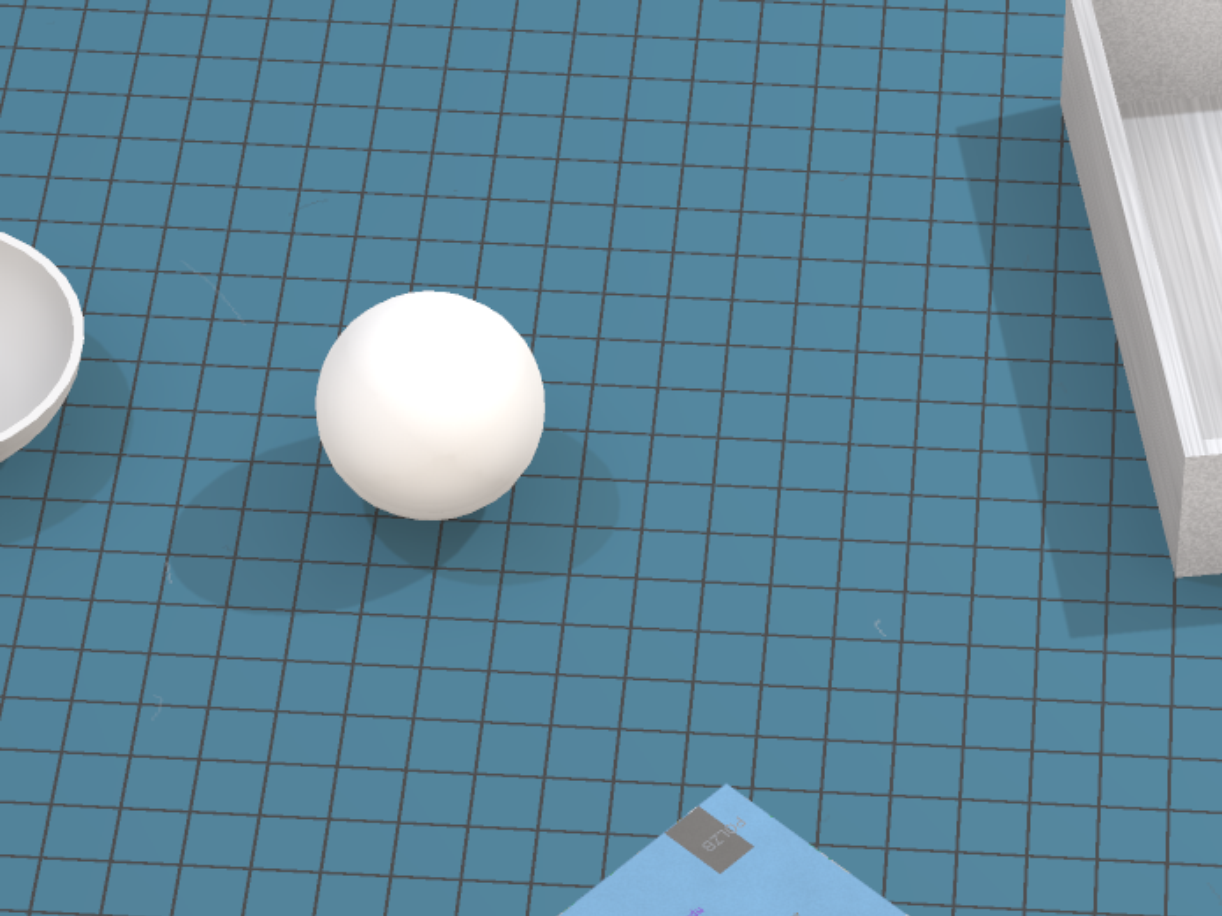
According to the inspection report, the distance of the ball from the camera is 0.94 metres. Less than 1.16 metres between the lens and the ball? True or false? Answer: true
